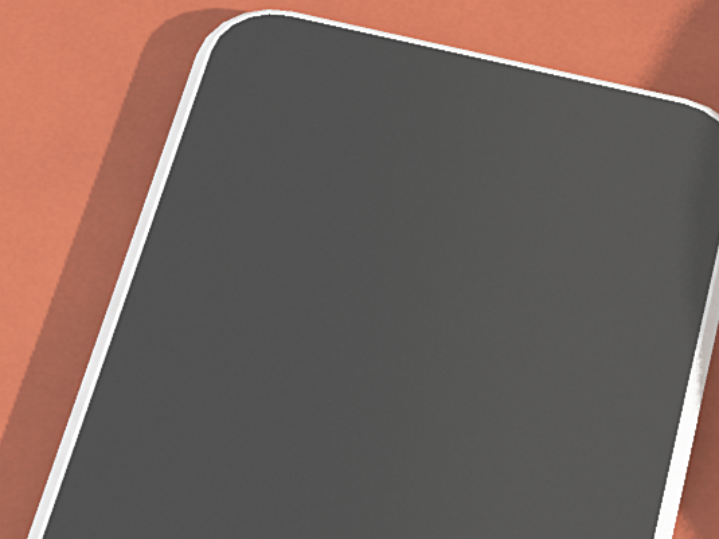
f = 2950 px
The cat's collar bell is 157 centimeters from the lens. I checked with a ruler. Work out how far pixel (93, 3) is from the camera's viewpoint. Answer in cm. 39.6 centimetres
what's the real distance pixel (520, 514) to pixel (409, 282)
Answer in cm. 3.4 centimetres
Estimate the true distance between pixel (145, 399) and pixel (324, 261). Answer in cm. 2.9 centimetres
